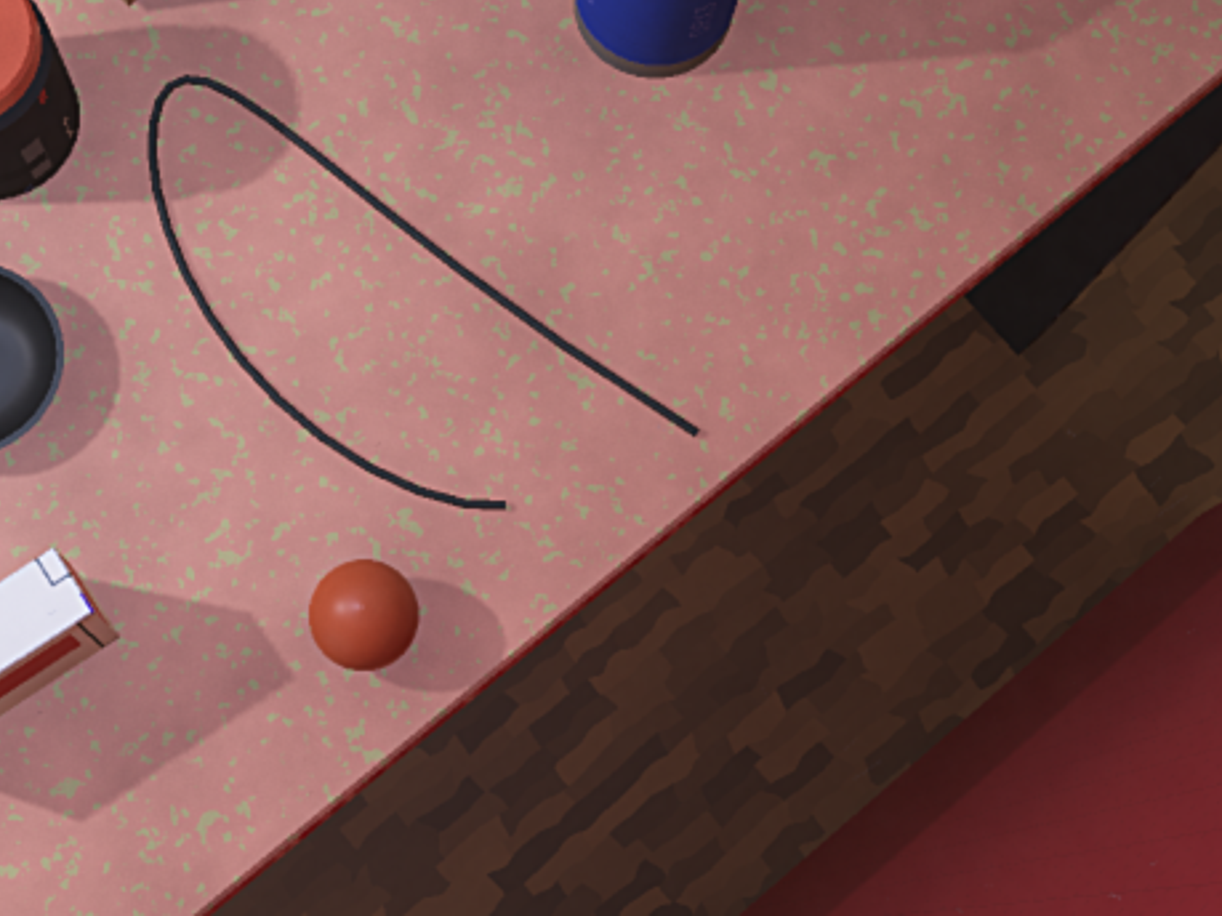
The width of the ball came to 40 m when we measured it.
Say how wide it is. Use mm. It looks closer to 40 millimetres, so I'd double-check that 40 m.
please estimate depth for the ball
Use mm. About 866 millimetres
